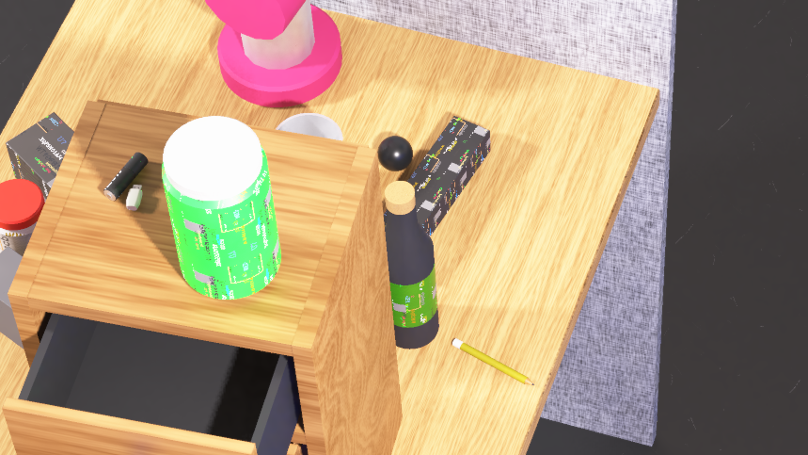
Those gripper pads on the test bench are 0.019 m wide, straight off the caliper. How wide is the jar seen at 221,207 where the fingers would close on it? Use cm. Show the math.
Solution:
Distance from the camera ≈ 223.4 cm
Edges: (170, 215), (272, 200)
Size in pixels = √((272 − 170)² + (215 − 200)²) = 103 px
Focal length ≈ 2660 px
Actual size = distance from the camera × size in pixels ÷ focal length = 223.4 × 103 ÷ 2660 = 8.7 cm
